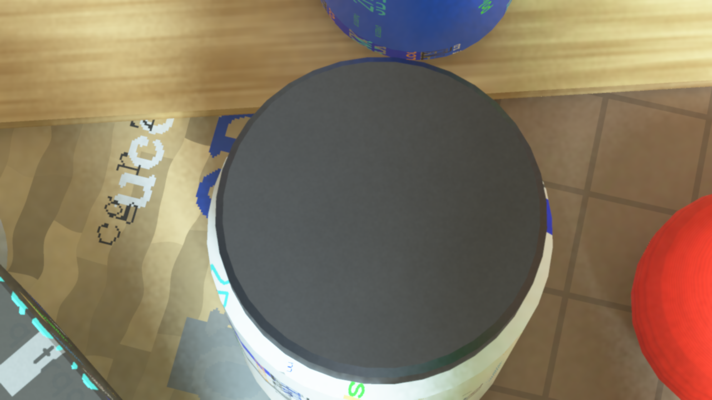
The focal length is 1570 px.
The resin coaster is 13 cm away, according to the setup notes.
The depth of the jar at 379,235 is 38.1 cm.
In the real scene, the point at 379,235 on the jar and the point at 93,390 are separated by 8.7 cm, point to point.
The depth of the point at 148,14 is 51.6 cm.
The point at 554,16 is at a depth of 51.6 cm.
